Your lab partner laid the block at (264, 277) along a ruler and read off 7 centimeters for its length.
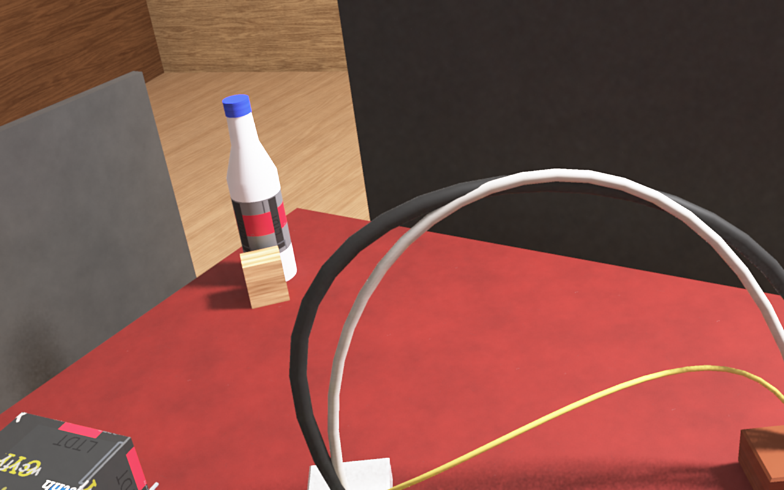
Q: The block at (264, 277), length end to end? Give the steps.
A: True span = 7.0 cm (as stated)
Answer: 7.0 cm
